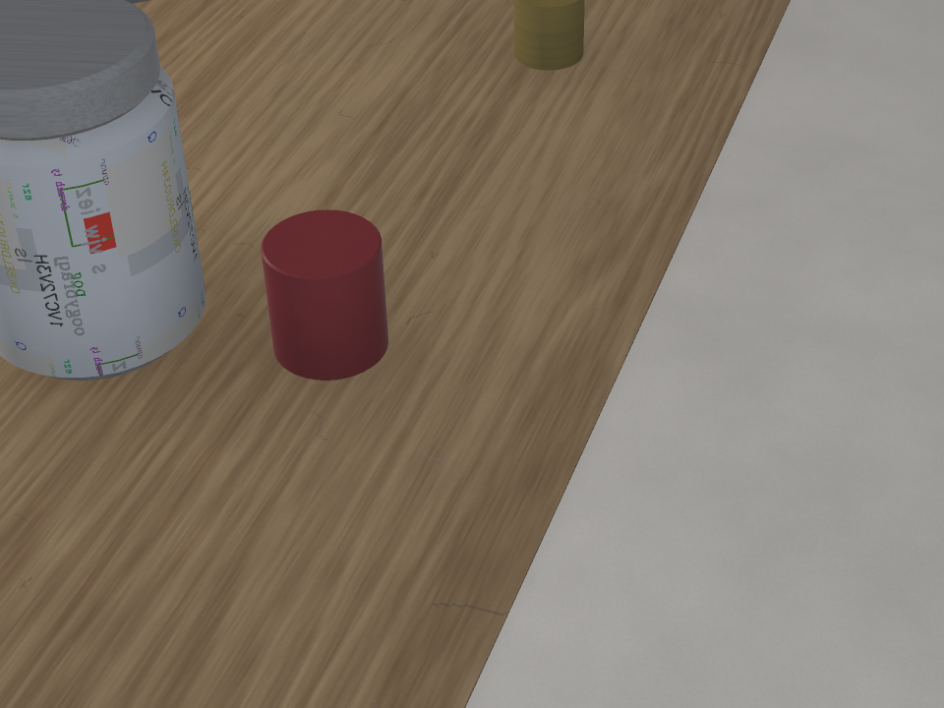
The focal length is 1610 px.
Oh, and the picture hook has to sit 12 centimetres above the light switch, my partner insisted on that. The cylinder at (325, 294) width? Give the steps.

Depth ≈ 45.5 cm
Edges: (268, 301), (385, 289)
Size in pixels = √((385 − 268)² + (301 − 289)²) = 118 px
Physical size = depth × size in pixels / focal length = 45.5 × 118 / 1610 = 3.3 cm
